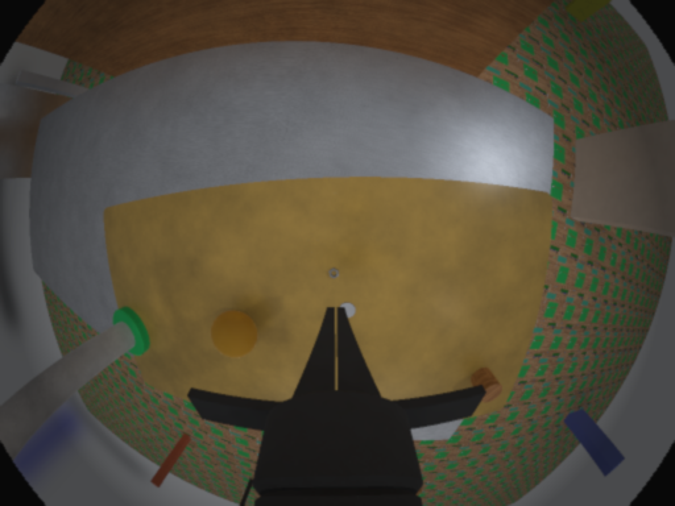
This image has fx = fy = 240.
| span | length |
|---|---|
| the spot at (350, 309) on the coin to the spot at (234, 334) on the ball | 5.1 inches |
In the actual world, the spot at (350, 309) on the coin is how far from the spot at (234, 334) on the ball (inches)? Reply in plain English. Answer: The answer is 5.1 inches.
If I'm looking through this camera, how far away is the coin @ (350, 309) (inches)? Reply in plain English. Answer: Depth: 10.3 inches.
